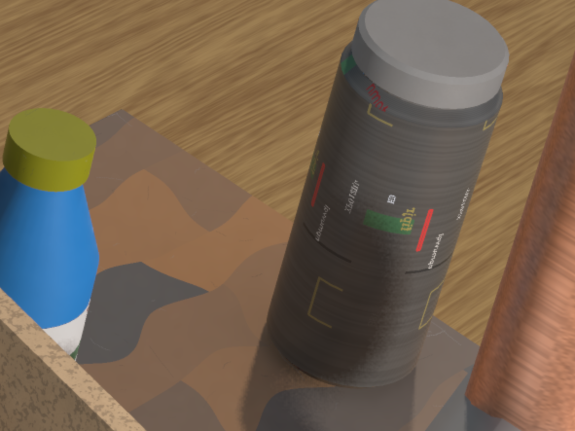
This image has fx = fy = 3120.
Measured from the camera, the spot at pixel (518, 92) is 2982 millimeters away.
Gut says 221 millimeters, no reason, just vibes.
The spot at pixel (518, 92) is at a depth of 2982 millimeters.
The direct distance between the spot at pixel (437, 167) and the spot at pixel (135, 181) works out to 192 millimeters.
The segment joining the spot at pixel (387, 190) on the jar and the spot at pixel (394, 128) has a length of 27 millimeters.
